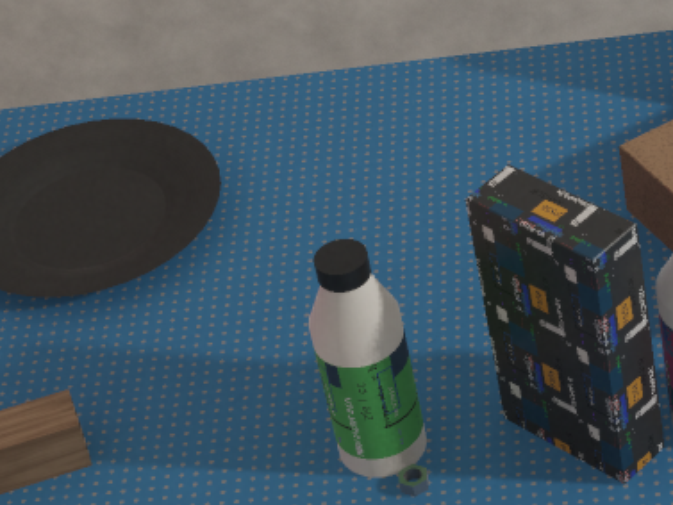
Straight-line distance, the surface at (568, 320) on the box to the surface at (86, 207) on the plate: 0.44 meters.
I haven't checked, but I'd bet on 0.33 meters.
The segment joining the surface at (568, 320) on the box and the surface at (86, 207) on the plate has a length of 0.44 meters.
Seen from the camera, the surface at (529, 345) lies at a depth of 1.4 meters.
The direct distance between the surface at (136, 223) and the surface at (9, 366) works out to 0.14 meters.
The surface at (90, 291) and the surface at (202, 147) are 0.15 meters apart.
